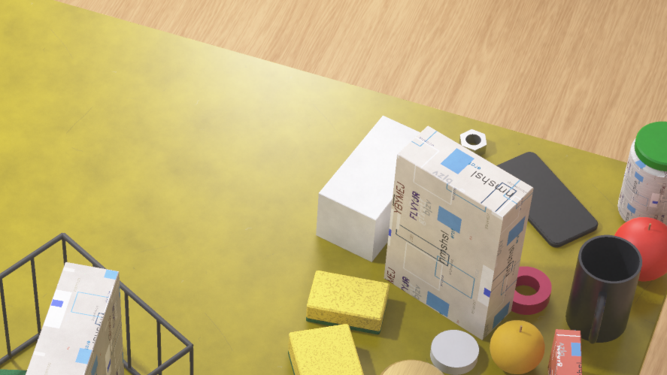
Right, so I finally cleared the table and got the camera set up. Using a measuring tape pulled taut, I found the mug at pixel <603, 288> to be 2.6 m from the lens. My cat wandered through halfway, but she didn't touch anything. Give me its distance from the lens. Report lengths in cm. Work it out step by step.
Depth = 260.0 cm, as given
There's nothing to calculate: the depth is 260.0 cm.
